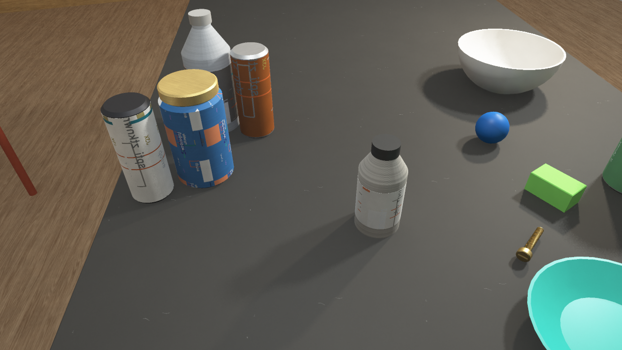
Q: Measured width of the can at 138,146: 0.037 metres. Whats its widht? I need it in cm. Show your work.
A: Physical size = 3.7 cm, as given
There's nothing to calculate: the width is 3.7 cm.
